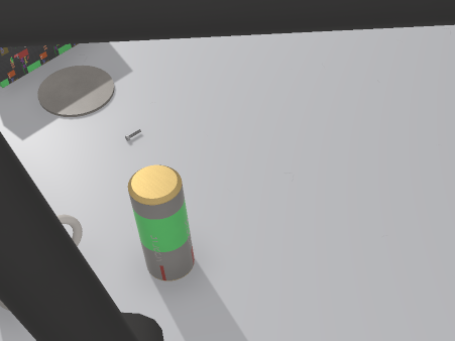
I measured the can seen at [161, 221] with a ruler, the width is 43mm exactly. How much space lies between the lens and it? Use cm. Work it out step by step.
Actual size = 4.3 cm (from the question)
Edges: (137, 229), (187, 216)
Size in the image = √((187 − 137)² + (229 − 216)²) = 52 px
Focal length ≈ 780 px
Depth = focal length × actual size ÷ size in the image = 780 × 4.3 ÷ 52 = 64.5 cm
